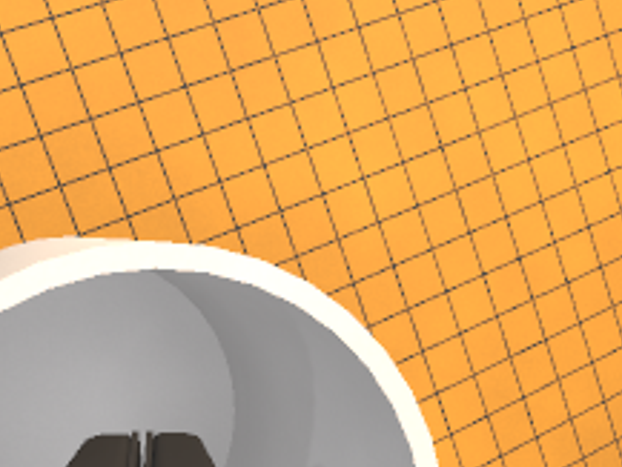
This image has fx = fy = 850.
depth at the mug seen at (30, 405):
16.4 centimetres
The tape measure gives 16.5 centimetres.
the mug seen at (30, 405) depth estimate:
16.5 centimetres
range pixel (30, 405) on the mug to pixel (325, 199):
7.8 centimetres
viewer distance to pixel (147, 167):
17.8 centimetres
